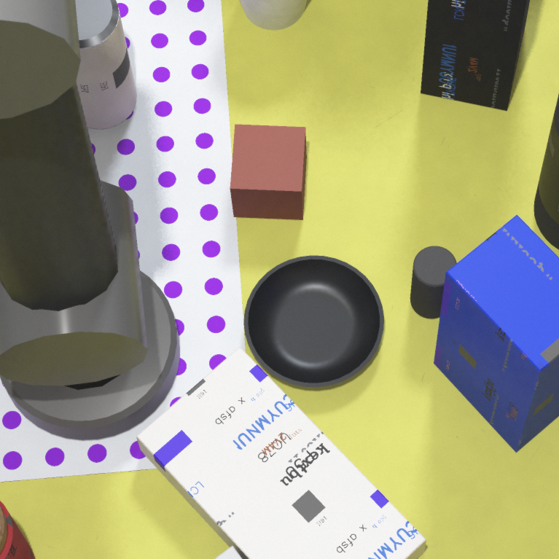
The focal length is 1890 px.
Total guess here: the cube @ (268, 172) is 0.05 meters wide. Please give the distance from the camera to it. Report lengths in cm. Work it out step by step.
Actual size ≈ 5.3 cm
Edge pixels: (231, 170), (306, 173)
Size in the image = √((306 − 231)² + (173 − 170)²) = 75 px
Distance from the camera = focal length × actual size ÷ size in the image = 1890 × 5.3 ÷ 75 = 133.6 cm
